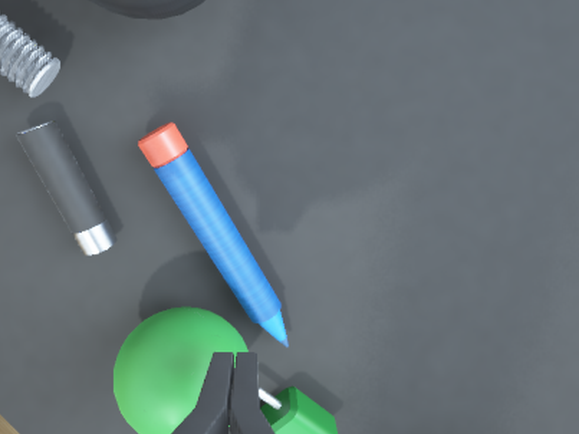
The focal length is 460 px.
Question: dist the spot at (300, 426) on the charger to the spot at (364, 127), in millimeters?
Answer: About 138mm.

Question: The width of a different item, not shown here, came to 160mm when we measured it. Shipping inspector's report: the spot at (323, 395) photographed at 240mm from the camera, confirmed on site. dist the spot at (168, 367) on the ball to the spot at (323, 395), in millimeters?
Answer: About 106mm.

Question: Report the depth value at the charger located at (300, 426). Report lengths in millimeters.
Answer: About 217mm.

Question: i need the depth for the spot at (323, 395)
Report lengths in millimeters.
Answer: 240mm.

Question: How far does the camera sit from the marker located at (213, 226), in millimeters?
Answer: About 183mm.

